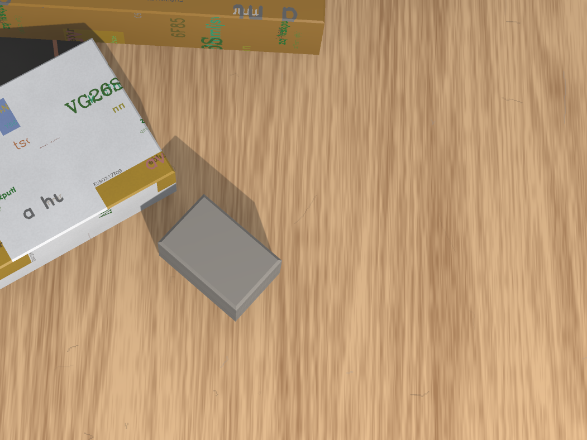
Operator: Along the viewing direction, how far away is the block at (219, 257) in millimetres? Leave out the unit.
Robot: 590
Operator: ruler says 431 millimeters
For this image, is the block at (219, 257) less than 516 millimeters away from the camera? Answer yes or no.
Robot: yes
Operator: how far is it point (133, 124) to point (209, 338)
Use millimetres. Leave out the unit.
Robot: 69
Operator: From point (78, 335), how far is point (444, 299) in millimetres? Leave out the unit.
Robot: 113
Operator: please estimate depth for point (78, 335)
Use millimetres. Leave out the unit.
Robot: 438
